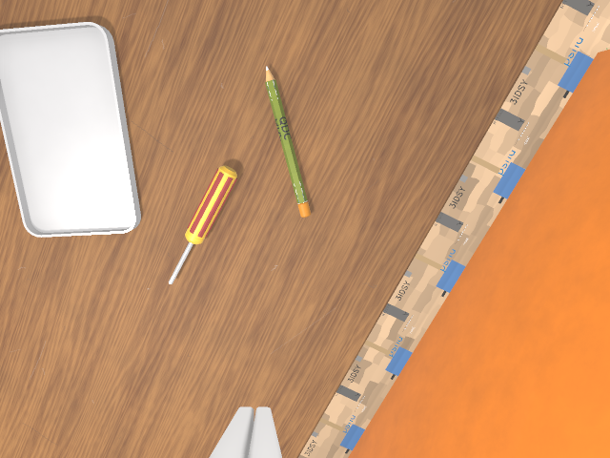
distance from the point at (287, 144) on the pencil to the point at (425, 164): 0.122 meters
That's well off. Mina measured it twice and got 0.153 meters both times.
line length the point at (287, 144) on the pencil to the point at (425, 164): 0.153 meters
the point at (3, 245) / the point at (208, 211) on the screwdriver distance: 0.27 meters
